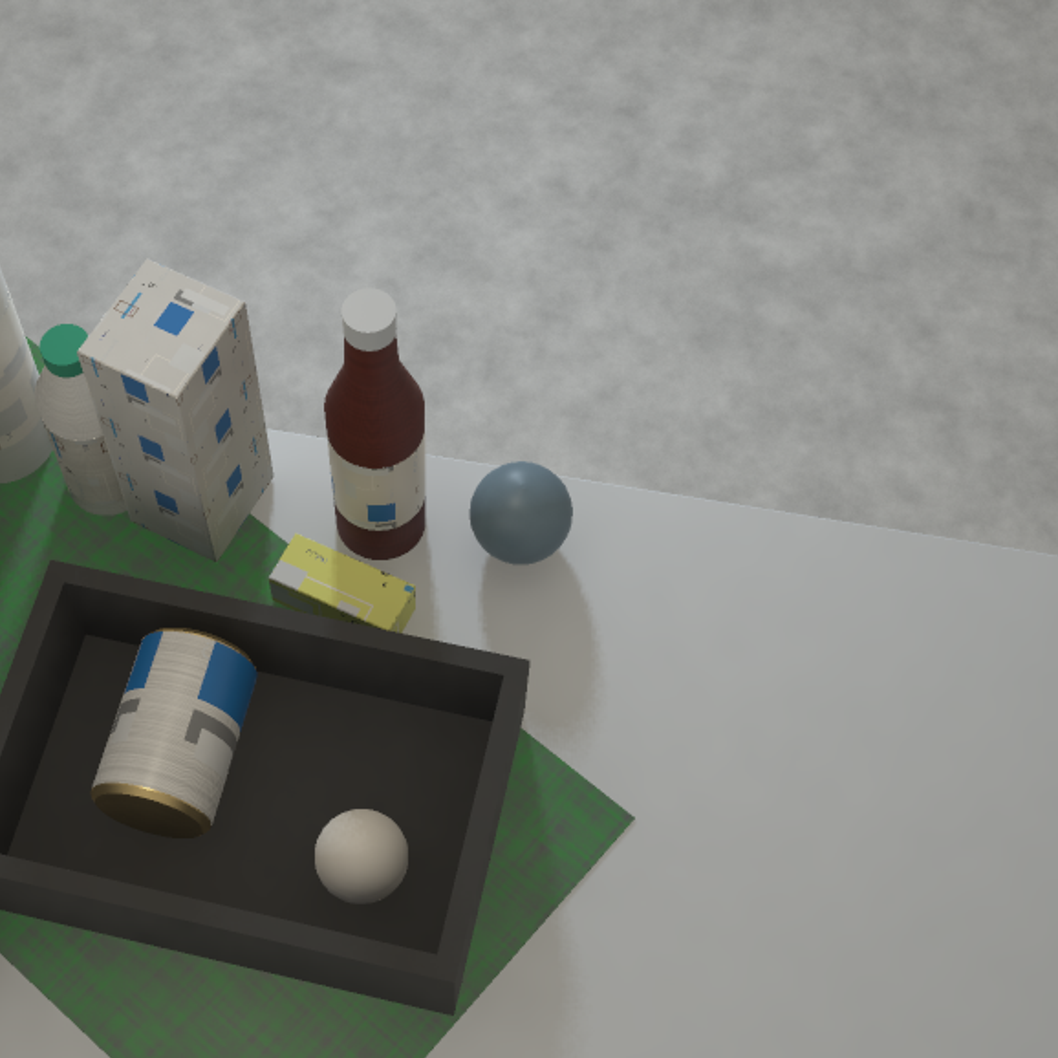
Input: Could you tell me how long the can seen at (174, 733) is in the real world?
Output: Maybe 4.8 in.
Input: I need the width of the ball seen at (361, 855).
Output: I'd say 2.1 in.
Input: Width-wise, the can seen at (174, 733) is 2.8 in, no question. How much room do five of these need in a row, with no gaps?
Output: It works out to 14 in.
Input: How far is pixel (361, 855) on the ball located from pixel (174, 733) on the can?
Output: 5.1 in
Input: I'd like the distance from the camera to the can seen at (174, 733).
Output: 39.8 in from the camera.
